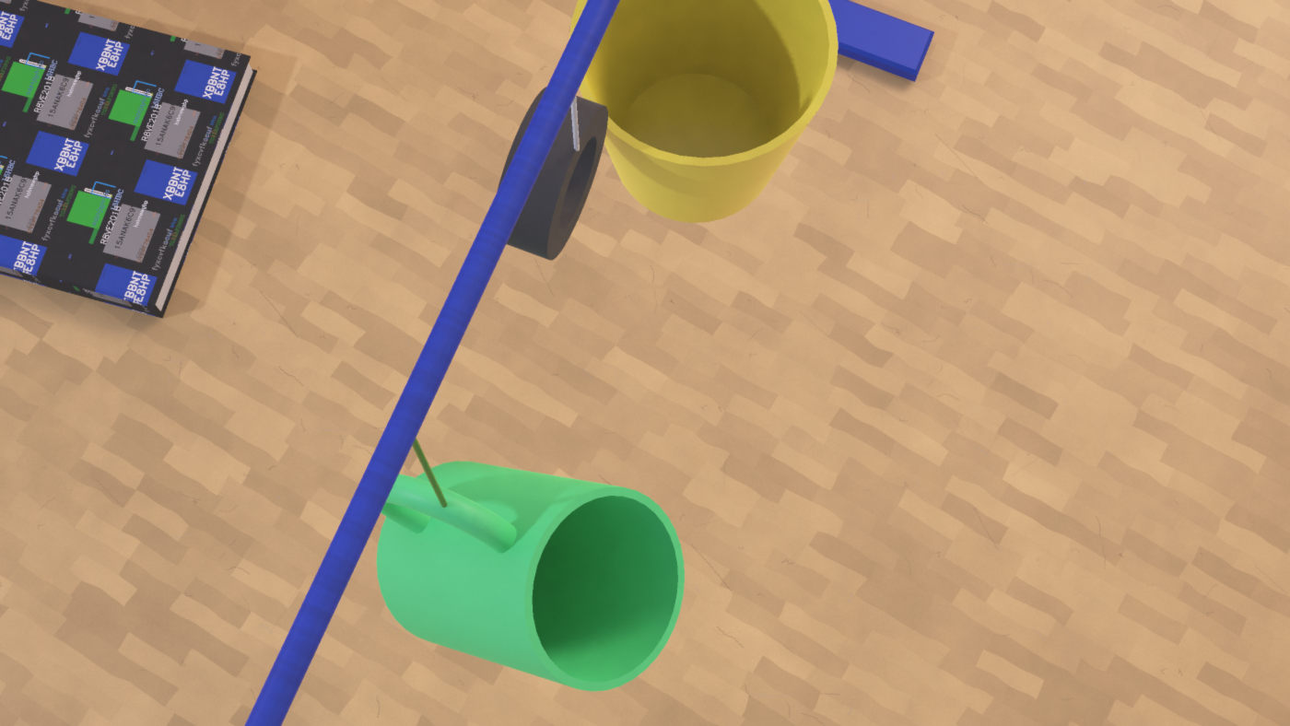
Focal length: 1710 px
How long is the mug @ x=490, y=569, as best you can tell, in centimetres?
11 cm.
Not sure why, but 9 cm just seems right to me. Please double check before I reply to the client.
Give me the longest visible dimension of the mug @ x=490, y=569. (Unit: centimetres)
11 cm.
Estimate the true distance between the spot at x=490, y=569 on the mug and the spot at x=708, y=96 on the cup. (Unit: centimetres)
21.4 cm.
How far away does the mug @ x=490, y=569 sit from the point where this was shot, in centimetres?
55.6 cm.
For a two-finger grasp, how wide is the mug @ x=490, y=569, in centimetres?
6.5 cm.
